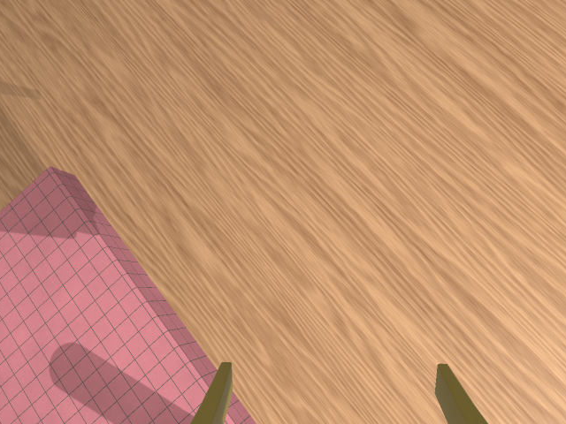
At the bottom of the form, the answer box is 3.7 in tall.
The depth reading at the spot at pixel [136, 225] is 45.5 in.
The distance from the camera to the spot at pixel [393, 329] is 37.3 in.
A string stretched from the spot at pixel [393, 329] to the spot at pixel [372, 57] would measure 26.6 in.
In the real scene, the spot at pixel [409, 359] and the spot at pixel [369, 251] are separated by 10 in, point to point.
